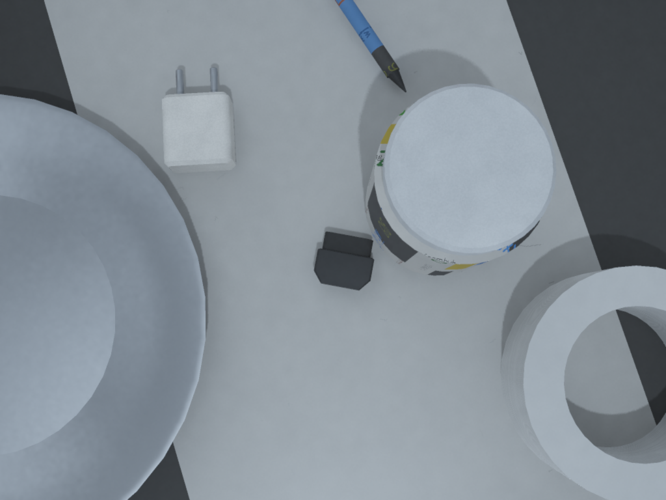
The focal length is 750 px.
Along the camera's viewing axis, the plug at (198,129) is 40 centimeters out.
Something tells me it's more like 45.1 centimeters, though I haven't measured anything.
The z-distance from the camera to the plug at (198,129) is 40 centimeters.
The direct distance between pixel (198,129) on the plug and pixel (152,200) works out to 4.6 centimeters.
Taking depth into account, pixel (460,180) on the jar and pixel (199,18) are 20.3 centimeters apart.
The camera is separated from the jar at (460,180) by 31.4 centimeters.
